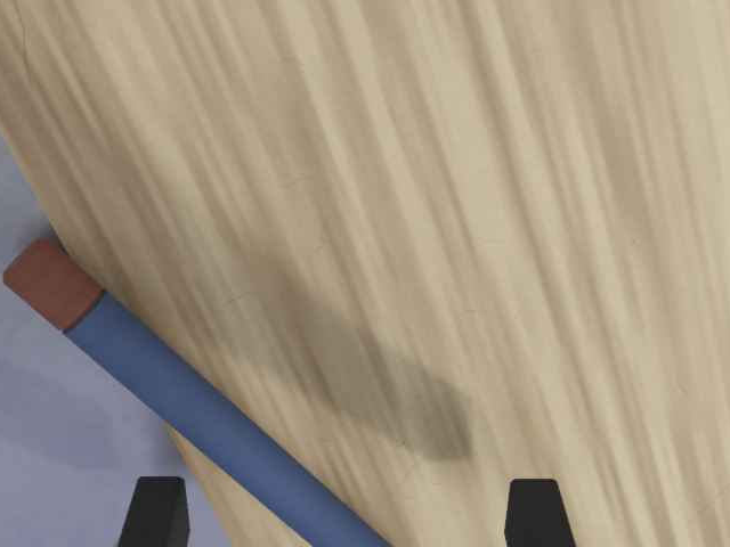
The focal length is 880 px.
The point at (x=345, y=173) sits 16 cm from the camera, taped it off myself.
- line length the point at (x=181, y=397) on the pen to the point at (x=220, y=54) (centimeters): 6.5
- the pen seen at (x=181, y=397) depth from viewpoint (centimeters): 16.8
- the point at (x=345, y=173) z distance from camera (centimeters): 16
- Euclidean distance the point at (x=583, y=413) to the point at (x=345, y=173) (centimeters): 7.4
